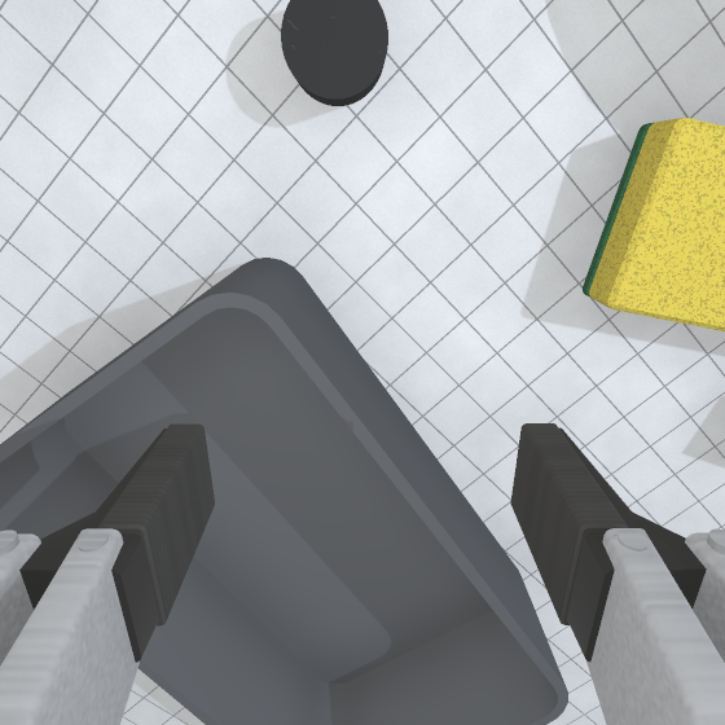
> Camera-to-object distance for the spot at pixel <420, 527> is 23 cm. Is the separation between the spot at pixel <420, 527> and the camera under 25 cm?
Yep.
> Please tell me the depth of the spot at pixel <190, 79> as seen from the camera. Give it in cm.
17 cm.
